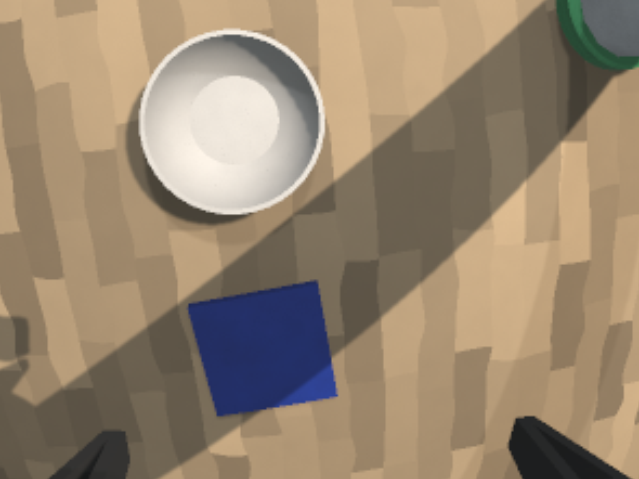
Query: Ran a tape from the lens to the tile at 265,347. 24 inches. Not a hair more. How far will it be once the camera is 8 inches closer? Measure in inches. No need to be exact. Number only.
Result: 16
